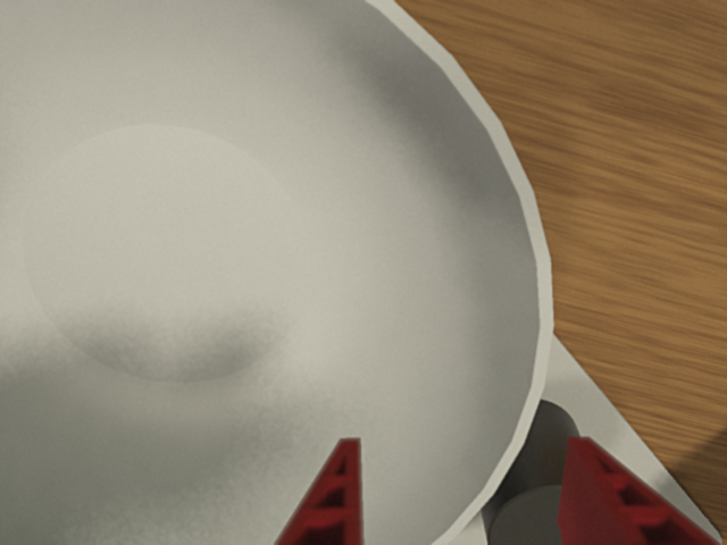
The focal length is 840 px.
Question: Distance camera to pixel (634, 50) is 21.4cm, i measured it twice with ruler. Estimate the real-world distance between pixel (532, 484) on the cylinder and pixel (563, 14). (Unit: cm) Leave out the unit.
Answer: 12.1

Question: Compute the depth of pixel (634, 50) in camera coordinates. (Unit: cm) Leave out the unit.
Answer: 21.4

